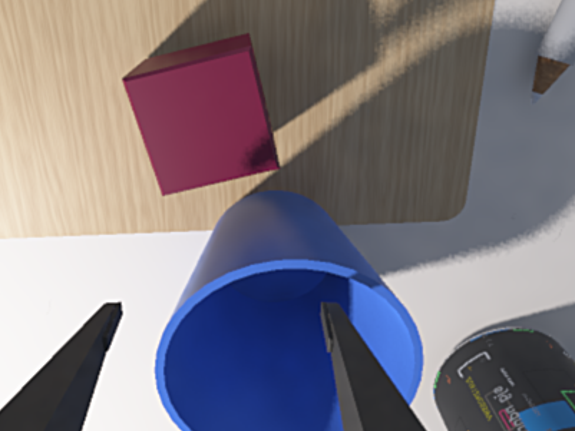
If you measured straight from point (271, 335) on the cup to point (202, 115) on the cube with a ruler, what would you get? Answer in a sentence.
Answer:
My estimate is 115 millimeters.
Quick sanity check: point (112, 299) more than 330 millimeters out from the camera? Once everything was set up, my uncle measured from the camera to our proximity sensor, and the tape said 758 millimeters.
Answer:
No.
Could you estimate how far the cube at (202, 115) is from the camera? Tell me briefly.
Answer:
Somewhere near 163 millimeters.
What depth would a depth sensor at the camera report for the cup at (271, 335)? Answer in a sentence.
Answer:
Its depth is about 232 millimeters.
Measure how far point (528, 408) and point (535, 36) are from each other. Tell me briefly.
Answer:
About 159 millimeters apart.
